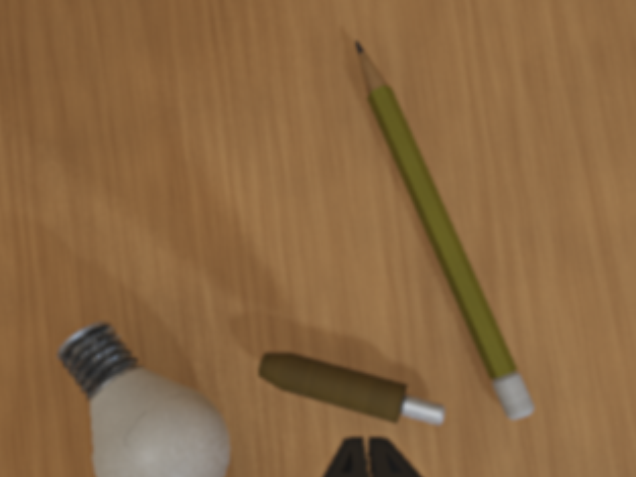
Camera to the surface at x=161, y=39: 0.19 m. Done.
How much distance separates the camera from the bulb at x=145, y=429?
0.141 m.

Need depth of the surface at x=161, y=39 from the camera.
0.19 m.

